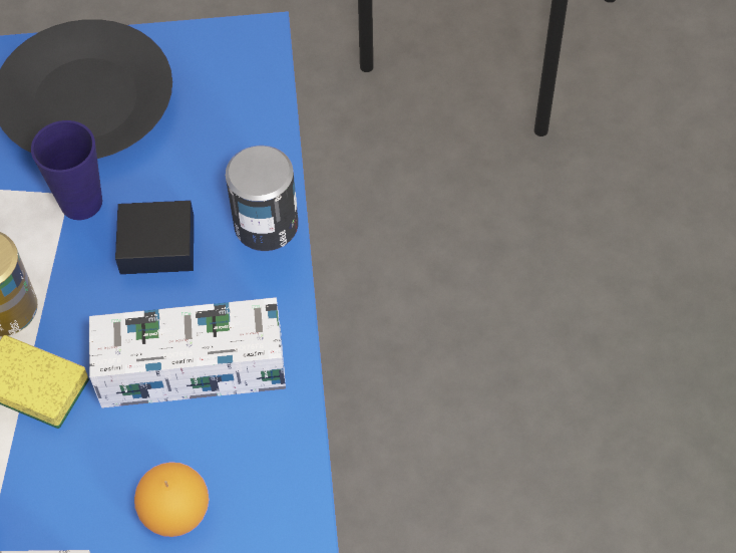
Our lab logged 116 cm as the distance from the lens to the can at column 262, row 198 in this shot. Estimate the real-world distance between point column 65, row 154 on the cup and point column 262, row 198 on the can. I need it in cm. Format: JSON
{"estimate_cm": 19}

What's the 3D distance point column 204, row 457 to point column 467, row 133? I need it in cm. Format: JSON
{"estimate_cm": 108}

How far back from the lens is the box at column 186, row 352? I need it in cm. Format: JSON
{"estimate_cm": 112}

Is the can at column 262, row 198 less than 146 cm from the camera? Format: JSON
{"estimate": true}

